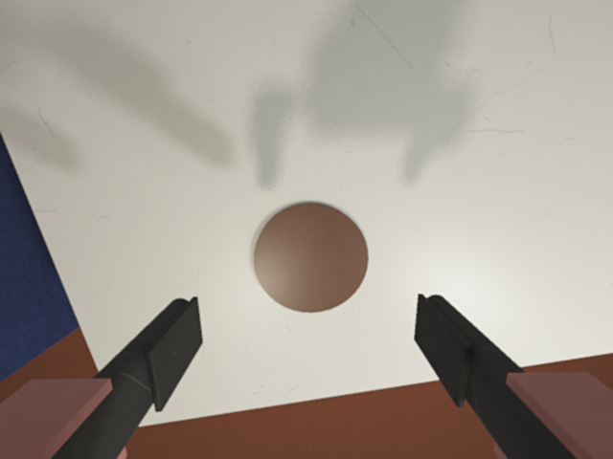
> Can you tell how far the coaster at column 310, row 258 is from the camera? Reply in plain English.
8.8 inches.
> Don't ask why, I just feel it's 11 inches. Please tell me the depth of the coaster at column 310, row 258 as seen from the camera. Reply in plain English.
That's 8.8 inches.
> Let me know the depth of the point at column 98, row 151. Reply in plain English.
I'd estimate 8.1 inches.
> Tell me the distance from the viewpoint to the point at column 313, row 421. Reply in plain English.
Roughly 46.3 inches.
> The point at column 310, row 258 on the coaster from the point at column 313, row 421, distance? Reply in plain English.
It's about 50.4 inches.
